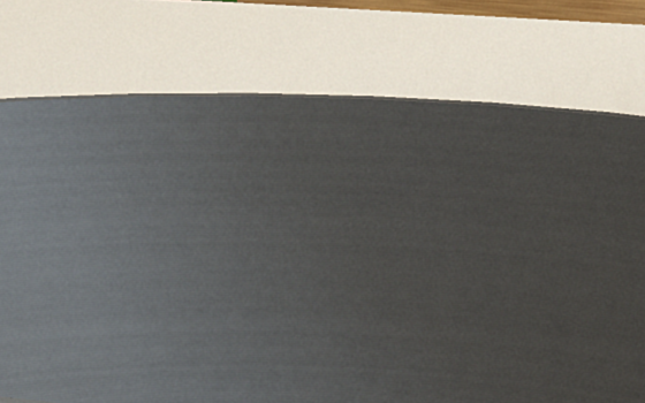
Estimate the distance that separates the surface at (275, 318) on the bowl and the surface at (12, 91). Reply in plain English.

approx 36.8 cm

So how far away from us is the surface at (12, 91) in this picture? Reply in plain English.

The depth is 91.9 cm.

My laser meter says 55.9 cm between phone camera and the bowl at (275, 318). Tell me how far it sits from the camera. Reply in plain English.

The answer is 55.9 cm.

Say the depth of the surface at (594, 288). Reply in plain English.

55.4 cm.

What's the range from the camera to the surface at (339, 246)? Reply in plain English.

56.4 cm.

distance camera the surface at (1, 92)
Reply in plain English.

The depth is 91.7 cm.

